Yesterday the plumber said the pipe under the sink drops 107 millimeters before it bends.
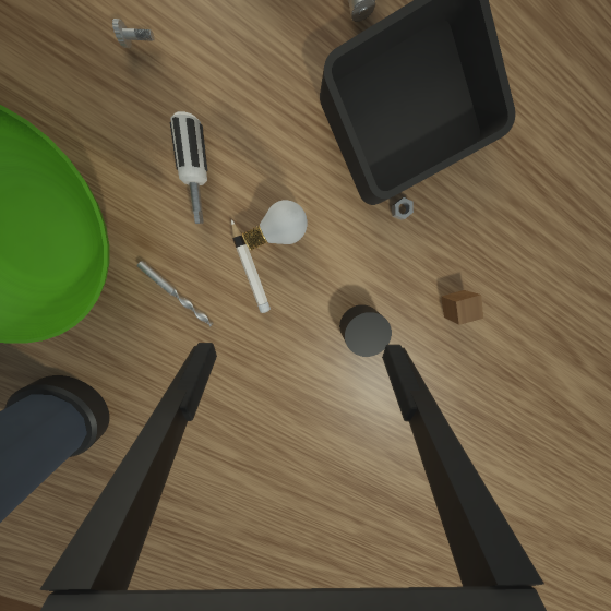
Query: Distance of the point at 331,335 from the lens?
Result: 250 millimeters
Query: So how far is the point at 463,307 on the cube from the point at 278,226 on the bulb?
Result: 184 millimeters
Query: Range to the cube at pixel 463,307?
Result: 222 millimeters
